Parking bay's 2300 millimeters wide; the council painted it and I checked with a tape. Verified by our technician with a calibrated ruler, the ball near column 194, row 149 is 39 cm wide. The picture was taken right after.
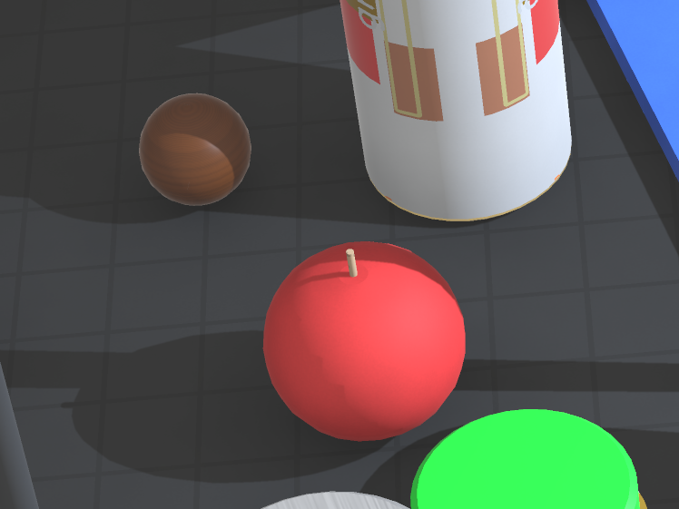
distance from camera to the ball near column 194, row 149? About 1204 millimeters.
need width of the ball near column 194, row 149 39 cm can't be right. It looks like about 39 millimeters.
